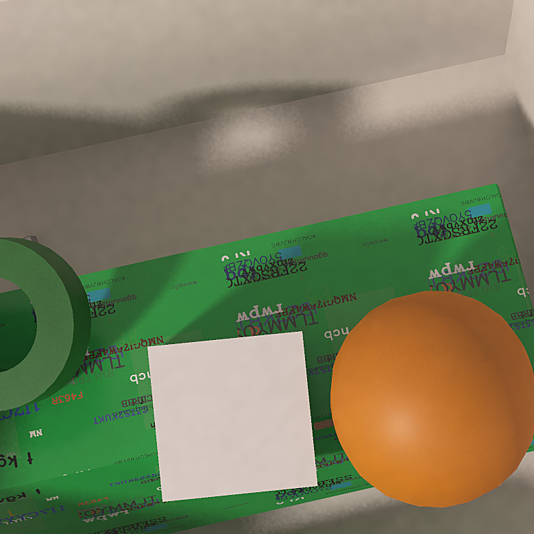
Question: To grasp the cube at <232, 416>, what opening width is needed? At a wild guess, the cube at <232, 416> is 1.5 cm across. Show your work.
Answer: Distance ≈ 77.0 cm
Edge pixels: (155, 424), (309, 408)
Apparent size = √((309 − 155)² + (424 − 408)²) = 155 px
Focal length ≈ 2420 px
Physical size = distance × apparent size ÷ focal length = 77.0 × 155 ÷ 2420 = 4.9 cm
